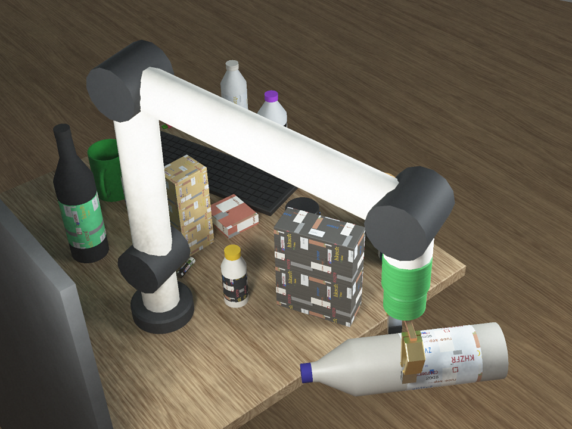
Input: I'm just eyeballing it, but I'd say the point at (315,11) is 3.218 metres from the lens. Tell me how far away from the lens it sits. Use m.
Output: ~4.091 metres.
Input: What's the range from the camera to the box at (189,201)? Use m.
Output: ~1.573 metres.
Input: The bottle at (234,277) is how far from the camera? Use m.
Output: ~1.488 metres.
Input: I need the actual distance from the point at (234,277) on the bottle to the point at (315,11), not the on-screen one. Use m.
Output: ~2.854 metres.
